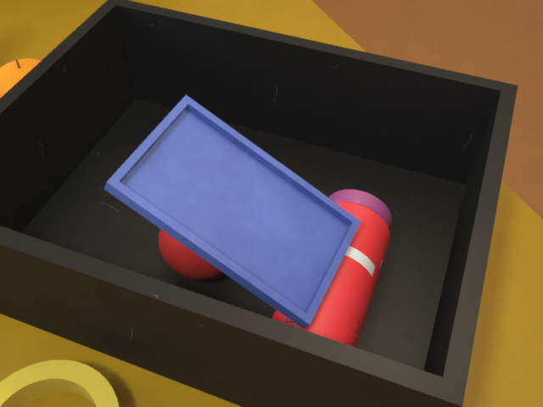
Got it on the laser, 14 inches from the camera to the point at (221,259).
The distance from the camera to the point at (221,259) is 14 inches.
